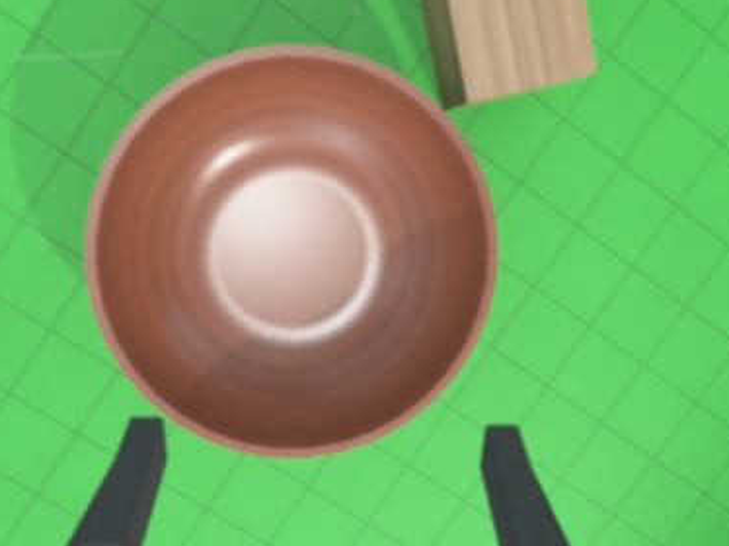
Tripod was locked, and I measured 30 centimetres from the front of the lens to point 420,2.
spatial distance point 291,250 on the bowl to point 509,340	9.3 centimetres
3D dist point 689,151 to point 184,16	19.6 centimetres
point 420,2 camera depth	30 centimetres
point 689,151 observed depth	32.1 centimetres
